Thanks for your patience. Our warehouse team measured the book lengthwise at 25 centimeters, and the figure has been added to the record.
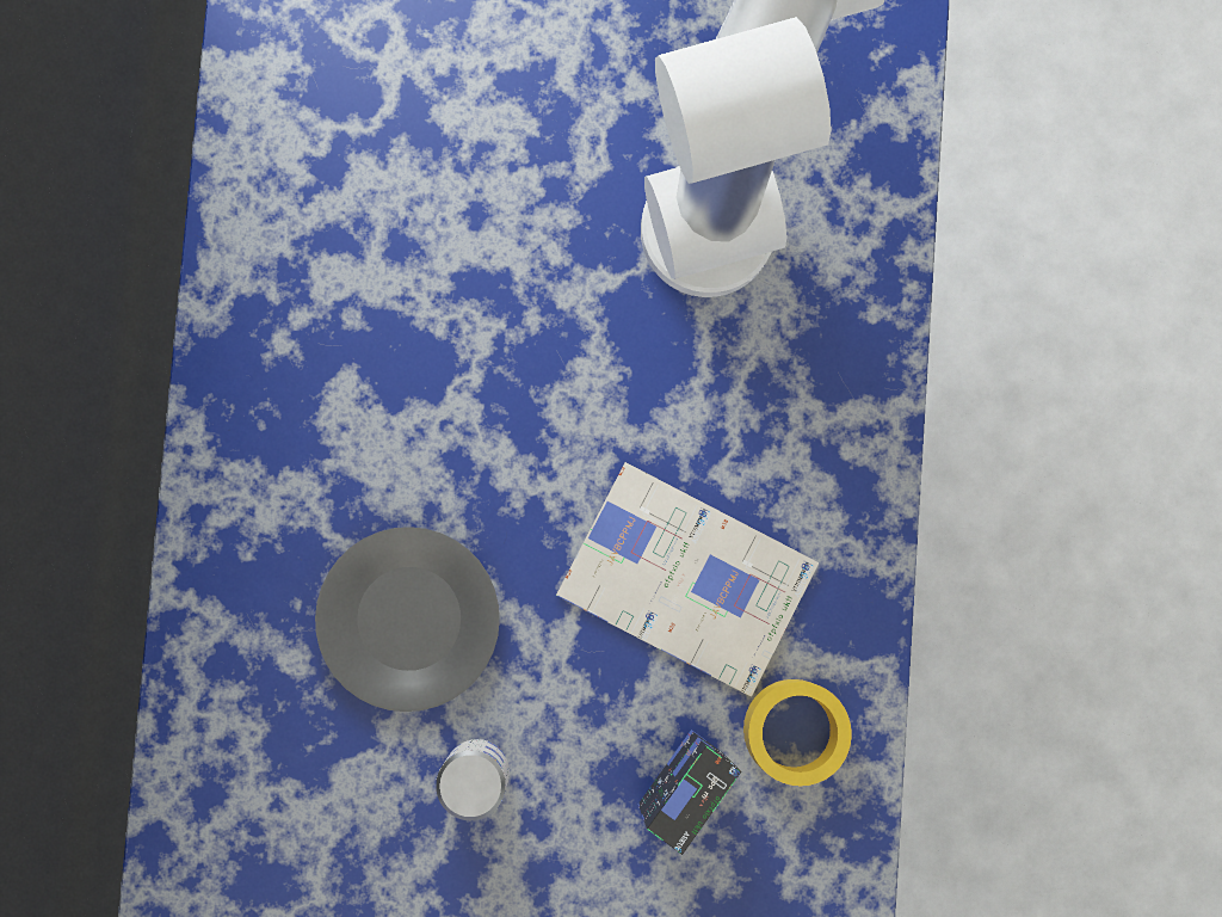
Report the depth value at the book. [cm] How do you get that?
Physical span ~ 25.0 cm (given)
Edge pixels: (591, 529), (784, 629)
Span in pixels = sqrt((784 - 591)**2 + (629 - 529)**2) = 217 px
Focal length ~ 1650 px
Depth = focal length * physical span / span in pixels = 1650 * 25.0 / 217 = 190.1 cm
